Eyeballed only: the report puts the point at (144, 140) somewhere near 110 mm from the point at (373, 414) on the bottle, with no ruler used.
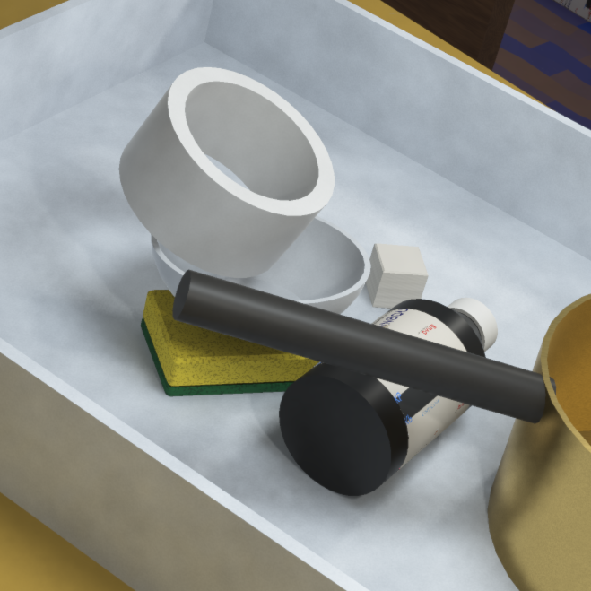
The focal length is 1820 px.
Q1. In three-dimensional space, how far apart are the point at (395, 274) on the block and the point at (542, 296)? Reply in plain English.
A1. The straight-line distance between the point at (395, 274) on the block and the point at (542, 296) is 102 mm.

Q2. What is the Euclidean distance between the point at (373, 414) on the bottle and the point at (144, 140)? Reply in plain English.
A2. The segment joining the point at (373, 414) on the bottle and the point at (144, 140) has a length of 173 mm.

